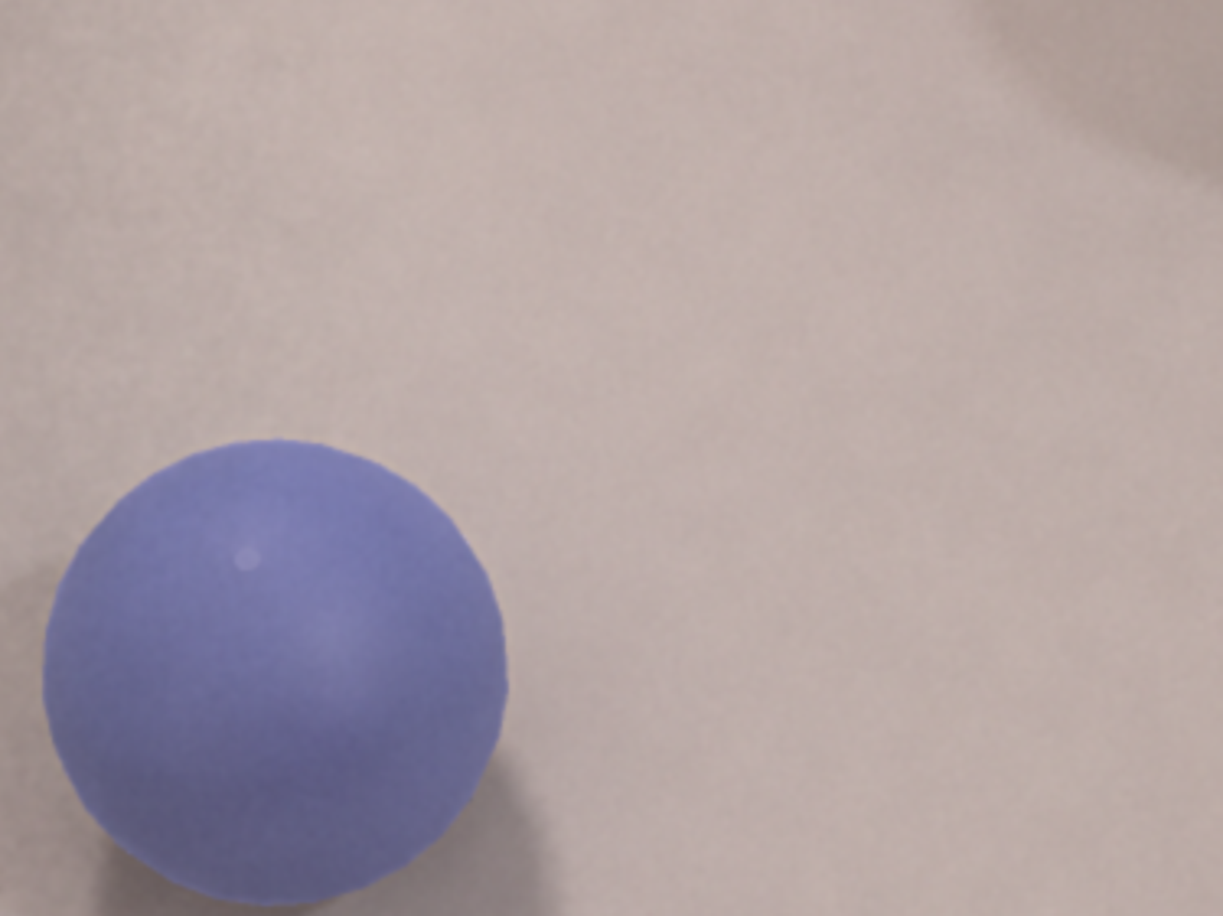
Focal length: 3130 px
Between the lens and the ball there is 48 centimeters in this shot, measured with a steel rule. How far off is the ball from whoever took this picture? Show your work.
Depth = 48.0 cm, as given
Answer: 48.0 cm
